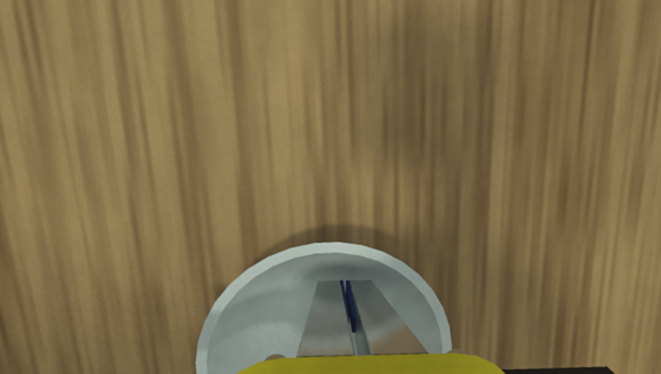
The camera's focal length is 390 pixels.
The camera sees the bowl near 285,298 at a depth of 5.1 in.
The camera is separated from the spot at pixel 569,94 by 5 in.
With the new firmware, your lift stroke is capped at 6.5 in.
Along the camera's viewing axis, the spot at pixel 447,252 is 5.3 in out.
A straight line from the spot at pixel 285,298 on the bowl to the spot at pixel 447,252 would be 2.3 in long.
